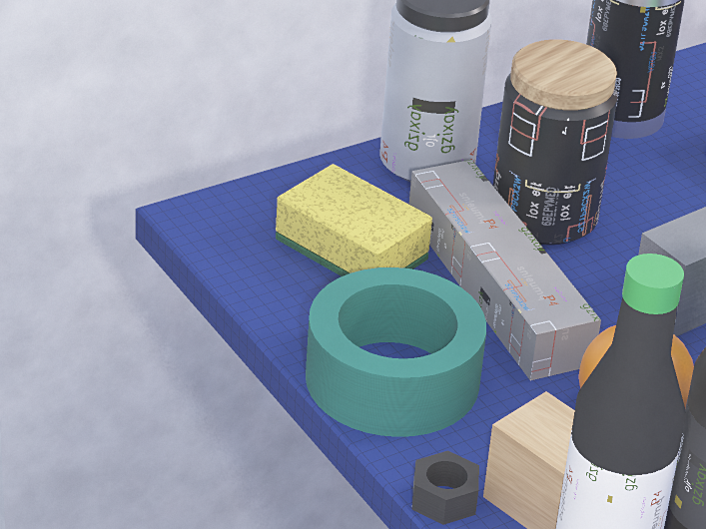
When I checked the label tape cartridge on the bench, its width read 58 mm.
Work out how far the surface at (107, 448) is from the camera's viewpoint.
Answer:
2025 mm
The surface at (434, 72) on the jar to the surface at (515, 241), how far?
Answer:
140 mm
